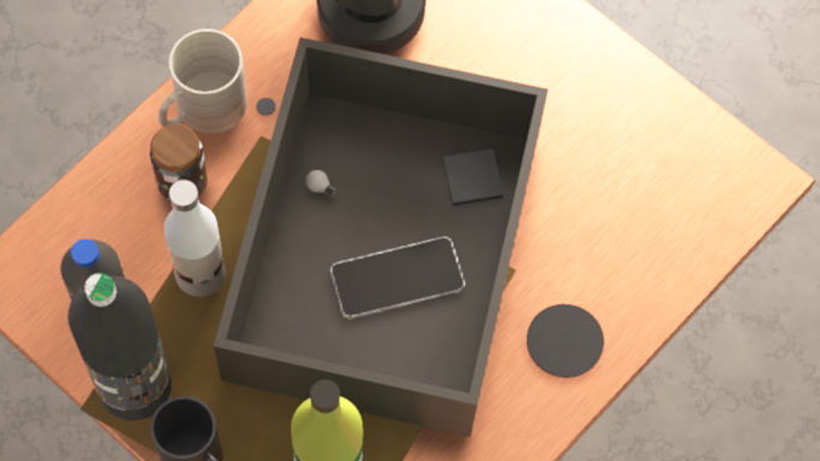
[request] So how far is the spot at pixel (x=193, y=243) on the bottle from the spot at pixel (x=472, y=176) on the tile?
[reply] 1.3 ft.
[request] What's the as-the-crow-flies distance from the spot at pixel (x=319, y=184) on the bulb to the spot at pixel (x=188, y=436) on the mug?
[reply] 1.1 ft.
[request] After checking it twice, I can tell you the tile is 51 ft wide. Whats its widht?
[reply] About 0.2 ft, going by the photo. Is 51 ft a typo?
